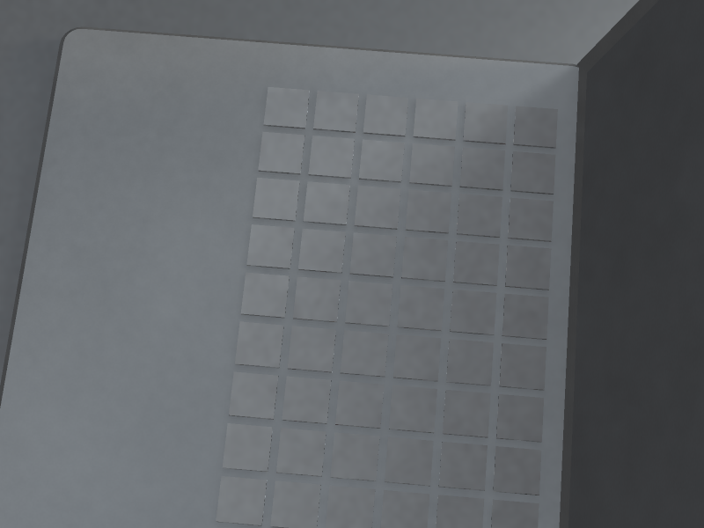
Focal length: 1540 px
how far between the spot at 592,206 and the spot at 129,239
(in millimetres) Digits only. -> 170
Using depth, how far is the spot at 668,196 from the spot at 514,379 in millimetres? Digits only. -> 95
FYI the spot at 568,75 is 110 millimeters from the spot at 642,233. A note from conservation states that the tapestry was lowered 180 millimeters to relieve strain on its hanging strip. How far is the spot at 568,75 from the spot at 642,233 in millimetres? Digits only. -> 110
